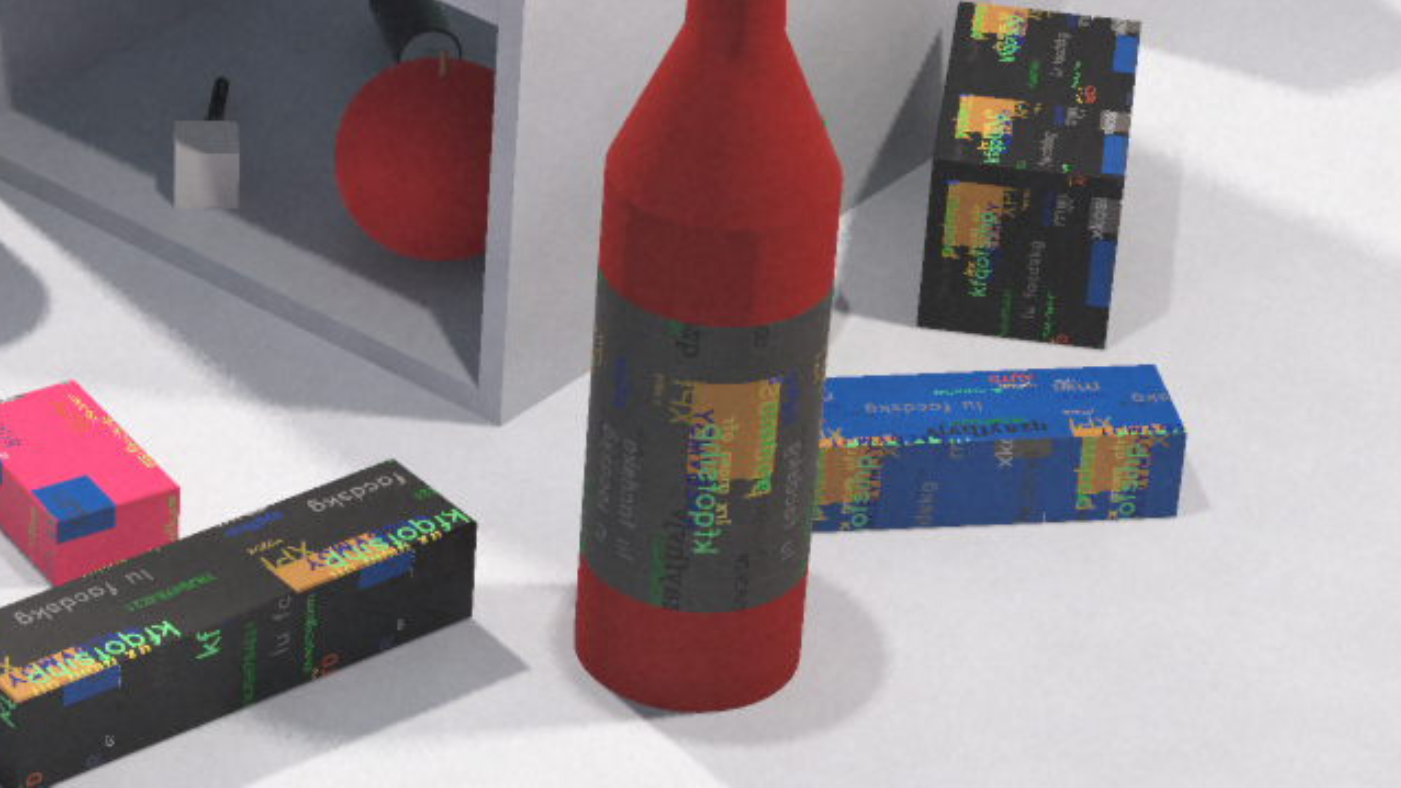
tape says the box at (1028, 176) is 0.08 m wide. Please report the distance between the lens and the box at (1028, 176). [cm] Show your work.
Physical span = 8.0 cm, as given
Endpoints: (934, 164), (1122, 185)
Span in pixels = √((1122 - 934)² + (185 - 164)²) = 189 px
Focal length ≈ 5740 px
Distance = focal length · physical span / span in pixels = 5740 · 8.0 / 189 = 243.0 cm
